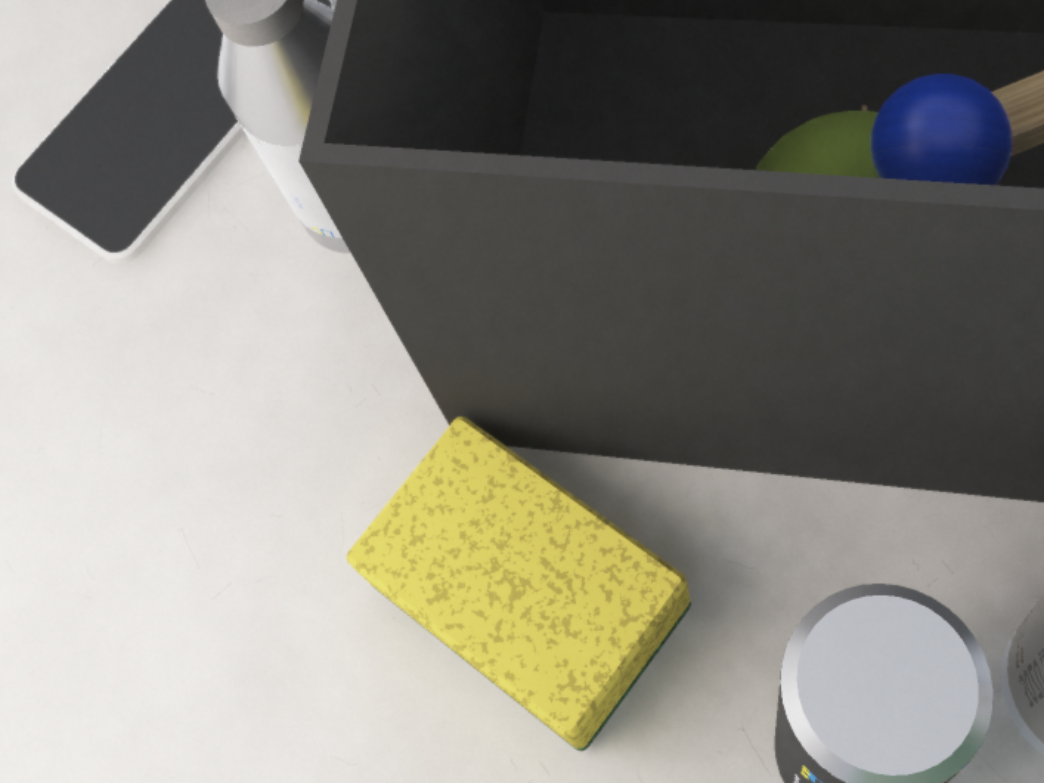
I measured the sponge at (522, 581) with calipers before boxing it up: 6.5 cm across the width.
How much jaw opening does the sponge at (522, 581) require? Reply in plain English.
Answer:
The sponge at (522, 581) has a width of 6.5 cm.
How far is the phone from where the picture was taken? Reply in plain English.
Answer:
The phone sits 63.1 cm from the camera.
